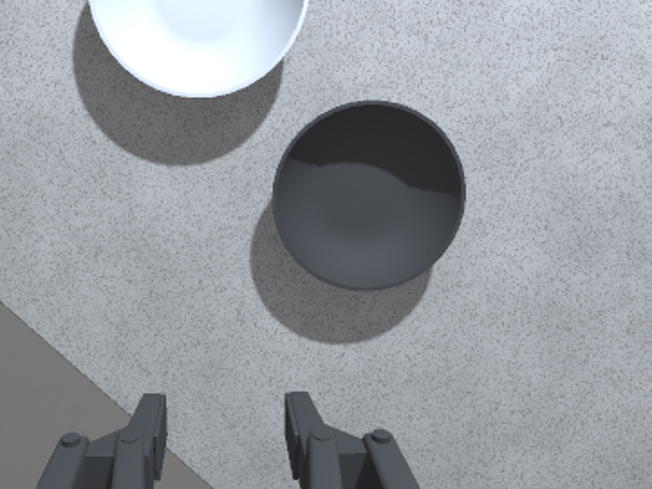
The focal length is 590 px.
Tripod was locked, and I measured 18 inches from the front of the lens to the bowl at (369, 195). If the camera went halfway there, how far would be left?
That would be 9 inches.
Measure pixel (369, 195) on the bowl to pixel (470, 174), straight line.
I get 3.1 inches.
